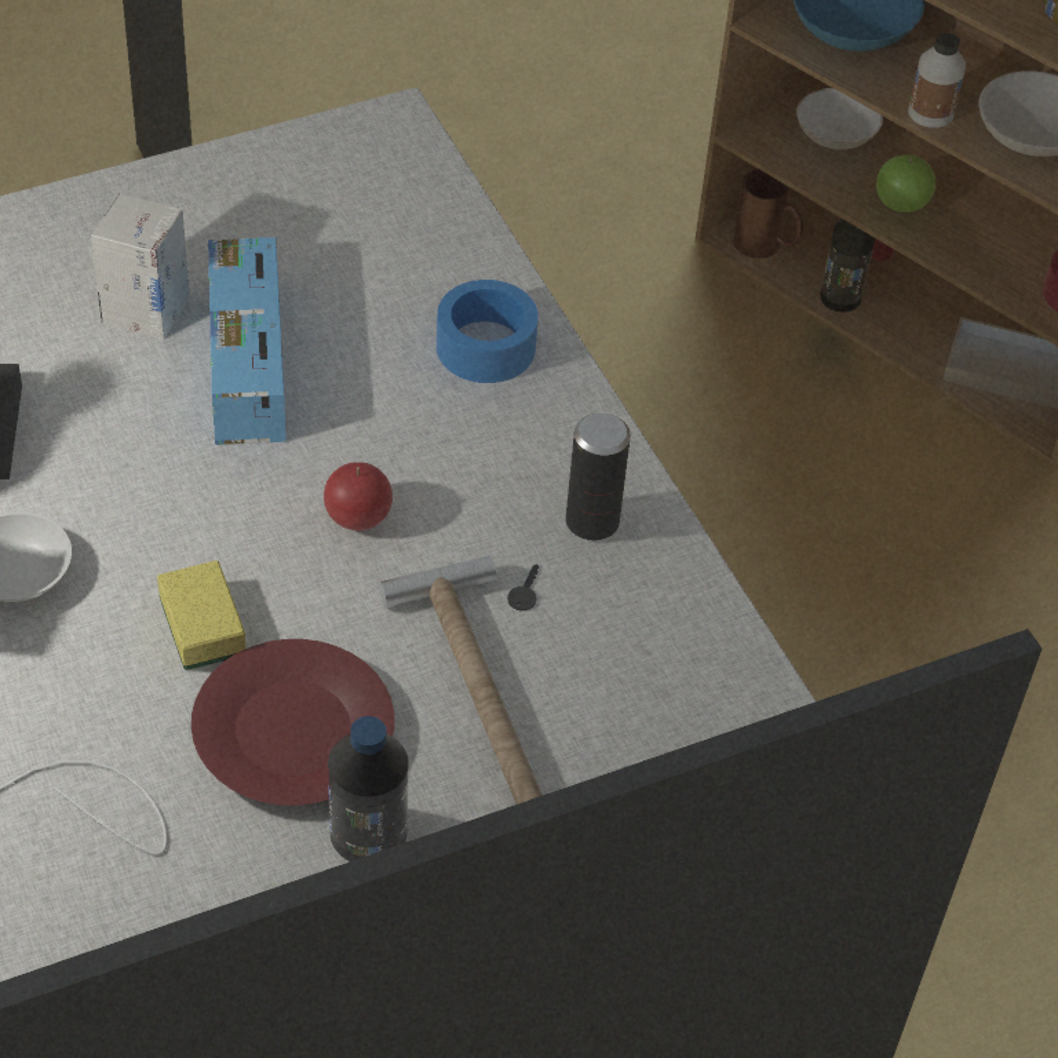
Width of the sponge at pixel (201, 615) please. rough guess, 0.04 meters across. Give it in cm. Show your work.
Depth ~ 218.6 cm
Edge pixels: (168, 625), (232, 603)
Size in the image = sqrt((232 - 168)**2 + (625 - 603)**2) = 68 px
Focal length ~ 2340 px
Physical size = depth * size in the image / focal length = 218.6 * 68 / 2340 = 6.4 cm
